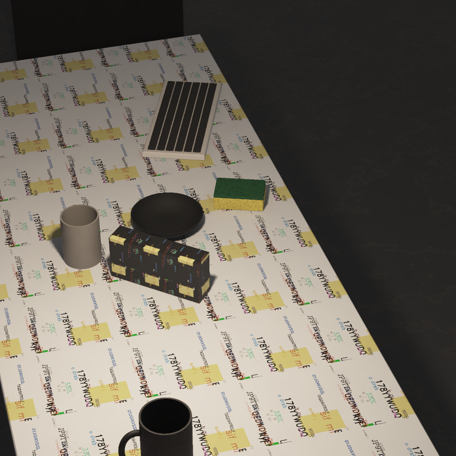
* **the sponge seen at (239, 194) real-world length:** 0.1 m
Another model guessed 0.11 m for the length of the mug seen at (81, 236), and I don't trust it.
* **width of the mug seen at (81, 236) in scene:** 0.07 m
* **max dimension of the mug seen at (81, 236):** 0.12 m
